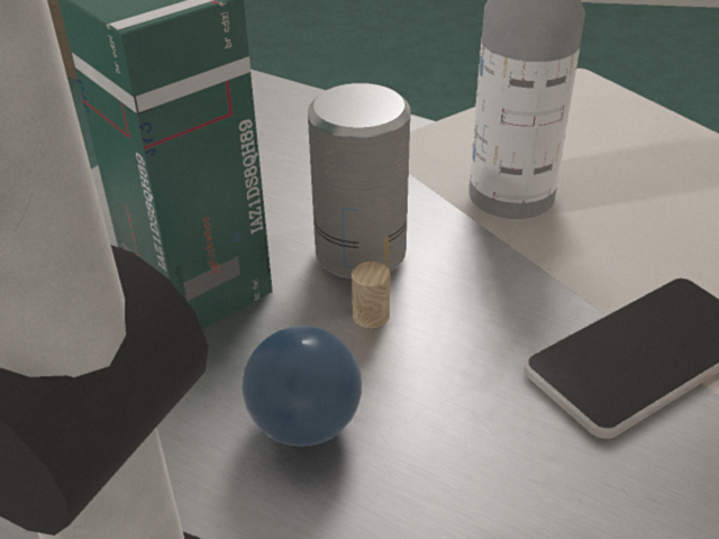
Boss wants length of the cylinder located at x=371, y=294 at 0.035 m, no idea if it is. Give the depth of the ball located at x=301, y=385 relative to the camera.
0.442 m
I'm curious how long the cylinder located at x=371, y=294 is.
0.043 m
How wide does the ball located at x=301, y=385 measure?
0.064 m
